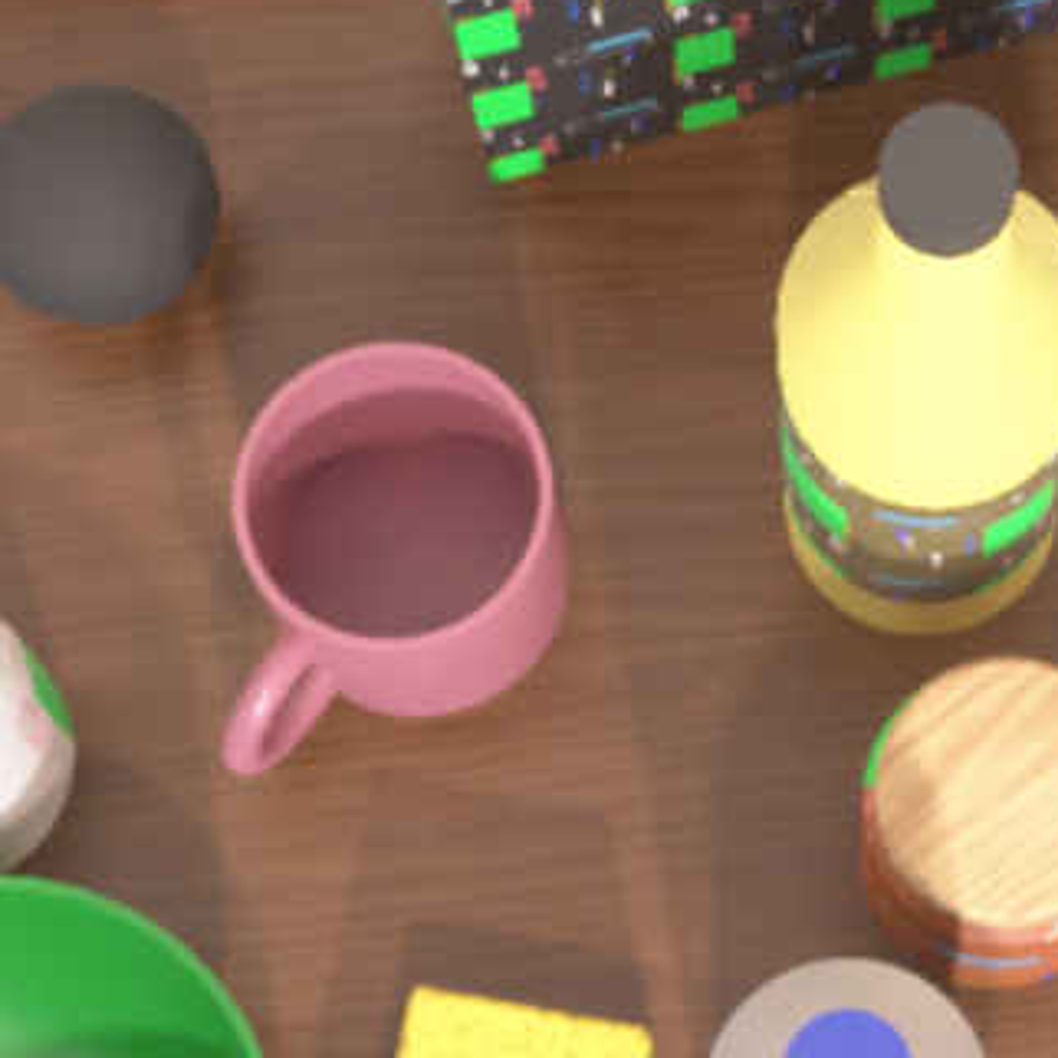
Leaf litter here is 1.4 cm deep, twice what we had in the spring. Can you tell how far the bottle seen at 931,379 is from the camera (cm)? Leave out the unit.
103.8
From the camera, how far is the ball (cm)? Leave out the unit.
120
